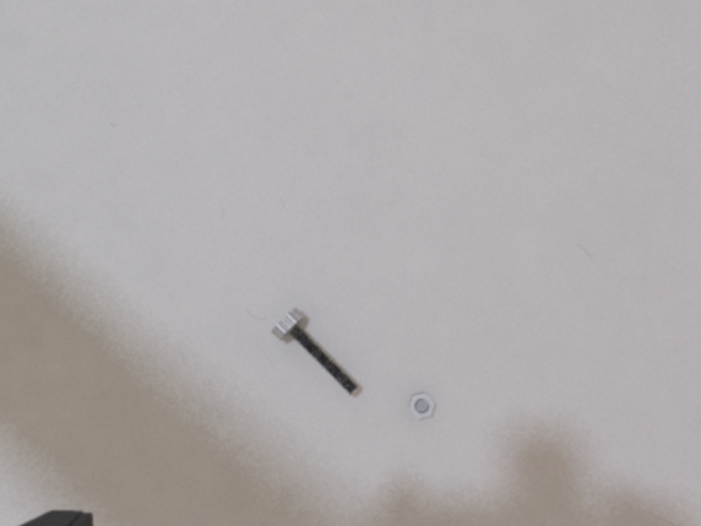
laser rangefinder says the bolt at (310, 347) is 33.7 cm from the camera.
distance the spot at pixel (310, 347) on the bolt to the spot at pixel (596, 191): 18.9 cm
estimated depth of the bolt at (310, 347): 33.7 cm
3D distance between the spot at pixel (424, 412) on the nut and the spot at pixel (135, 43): 27.9 cm
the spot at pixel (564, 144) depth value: 35.4 cm
